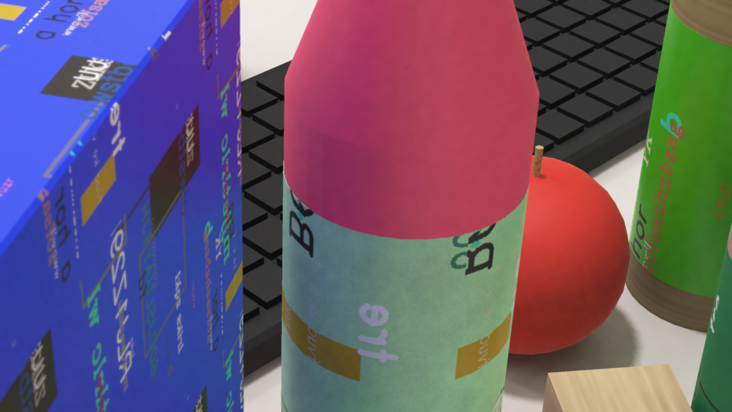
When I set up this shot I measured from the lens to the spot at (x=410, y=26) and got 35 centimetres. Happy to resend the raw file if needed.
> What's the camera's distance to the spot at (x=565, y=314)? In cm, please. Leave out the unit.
50.4
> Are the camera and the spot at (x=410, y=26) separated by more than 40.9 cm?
no
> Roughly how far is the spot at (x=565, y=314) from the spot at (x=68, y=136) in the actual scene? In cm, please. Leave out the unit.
28.6
